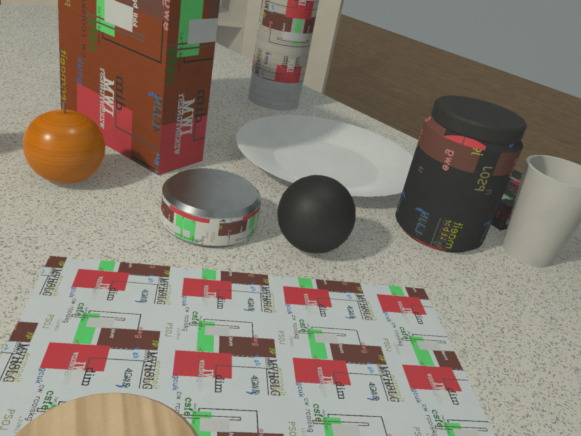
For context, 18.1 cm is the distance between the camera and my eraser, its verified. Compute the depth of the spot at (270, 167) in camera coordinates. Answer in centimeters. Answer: Approximately 58.3 cm.
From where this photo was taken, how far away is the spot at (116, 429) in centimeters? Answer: Approximately 17.2 cm.
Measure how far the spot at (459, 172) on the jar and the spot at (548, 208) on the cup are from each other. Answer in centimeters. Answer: Approximately 9 cm.
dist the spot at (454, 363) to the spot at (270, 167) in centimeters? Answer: Approximately 28.3 cm.
